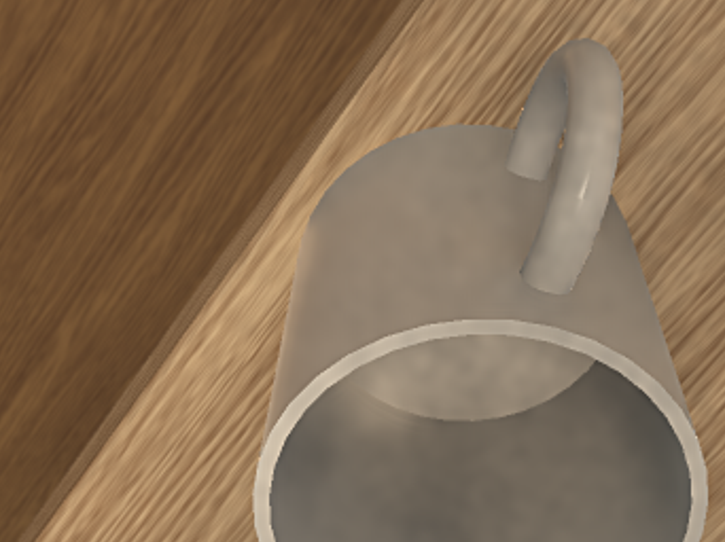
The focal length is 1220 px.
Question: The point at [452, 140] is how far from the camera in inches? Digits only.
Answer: 10.8

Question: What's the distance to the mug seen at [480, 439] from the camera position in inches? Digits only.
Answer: 12.1

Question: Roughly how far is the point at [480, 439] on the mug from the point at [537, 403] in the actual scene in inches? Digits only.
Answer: 0.7

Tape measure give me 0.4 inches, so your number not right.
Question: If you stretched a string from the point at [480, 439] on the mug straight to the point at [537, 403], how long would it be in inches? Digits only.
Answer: 0.4

